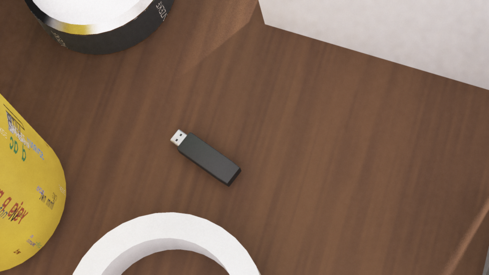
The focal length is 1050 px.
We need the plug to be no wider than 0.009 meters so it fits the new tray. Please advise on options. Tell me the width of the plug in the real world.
0.013 meters
